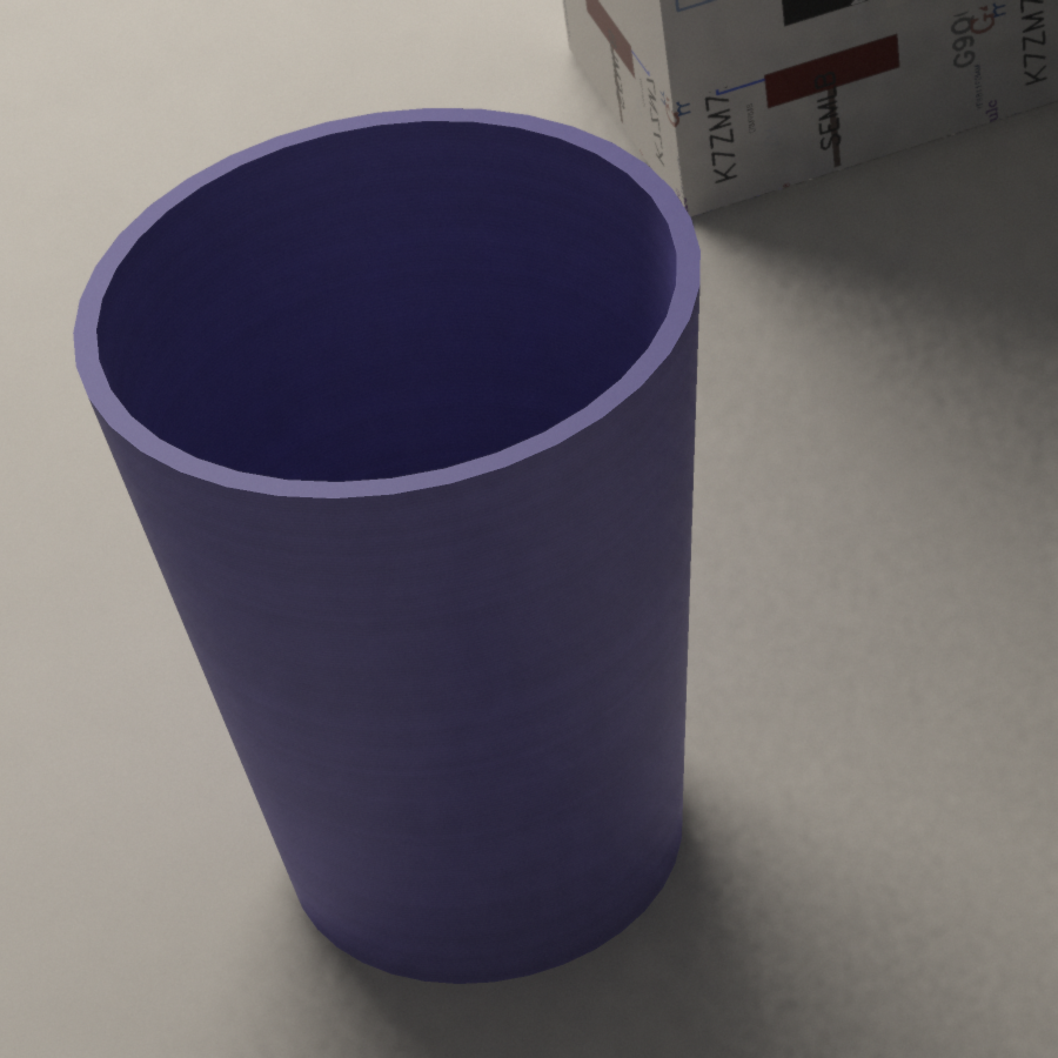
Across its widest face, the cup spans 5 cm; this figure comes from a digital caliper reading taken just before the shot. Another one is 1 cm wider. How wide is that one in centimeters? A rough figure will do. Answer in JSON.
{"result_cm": 6}
